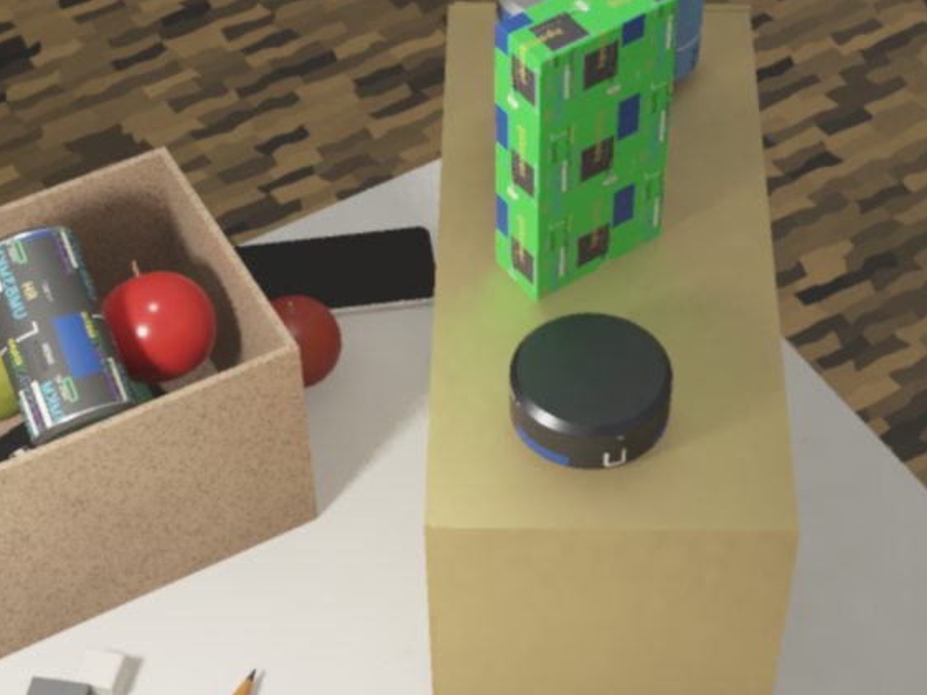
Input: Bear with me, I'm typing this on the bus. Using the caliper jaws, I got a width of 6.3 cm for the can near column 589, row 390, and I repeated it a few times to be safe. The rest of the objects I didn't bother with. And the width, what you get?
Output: 6.3 cm
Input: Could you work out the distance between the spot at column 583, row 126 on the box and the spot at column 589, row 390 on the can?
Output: 10.5 cm
